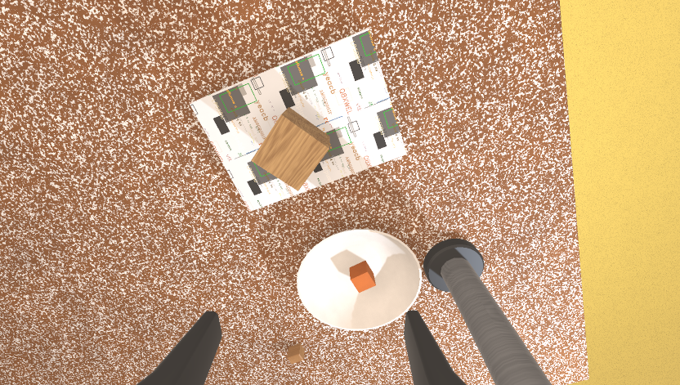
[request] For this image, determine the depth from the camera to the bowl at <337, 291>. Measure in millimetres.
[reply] 490
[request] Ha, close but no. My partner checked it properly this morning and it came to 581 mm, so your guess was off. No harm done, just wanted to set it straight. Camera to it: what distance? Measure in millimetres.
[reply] 581
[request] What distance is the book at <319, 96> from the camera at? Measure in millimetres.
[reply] 412
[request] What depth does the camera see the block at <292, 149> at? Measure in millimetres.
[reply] 369
